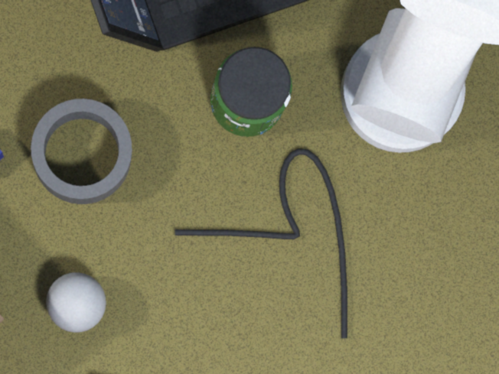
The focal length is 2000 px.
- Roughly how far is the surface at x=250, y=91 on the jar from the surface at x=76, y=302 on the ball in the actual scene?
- I'd say 0.27 meters.
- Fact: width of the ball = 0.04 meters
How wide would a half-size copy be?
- Going by the figure you gave, it's 0.02 meters.
